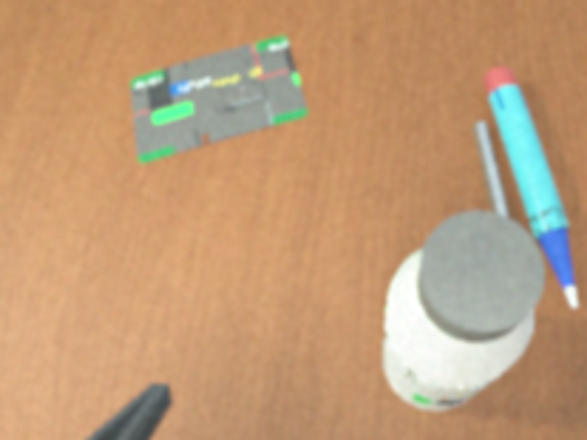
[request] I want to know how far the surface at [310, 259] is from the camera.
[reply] 26.5 cm.
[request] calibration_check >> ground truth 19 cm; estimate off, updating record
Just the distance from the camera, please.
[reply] 19 cm.
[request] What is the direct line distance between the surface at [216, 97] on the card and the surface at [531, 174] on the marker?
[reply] 11.2 cm.
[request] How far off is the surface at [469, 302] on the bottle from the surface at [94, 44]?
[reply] 19.9 cm.
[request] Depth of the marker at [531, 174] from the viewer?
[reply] 18.1 cm.
